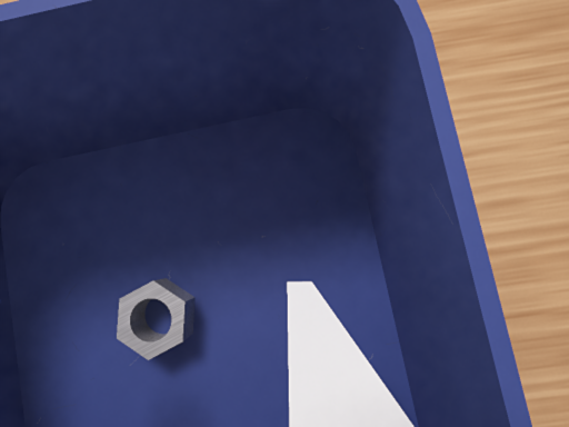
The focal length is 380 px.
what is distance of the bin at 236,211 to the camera approx. 0.159 metres
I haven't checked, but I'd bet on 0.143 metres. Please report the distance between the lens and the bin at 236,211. approx. 0.159 metres
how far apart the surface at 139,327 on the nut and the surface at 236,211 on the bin approx. 0.06 metres
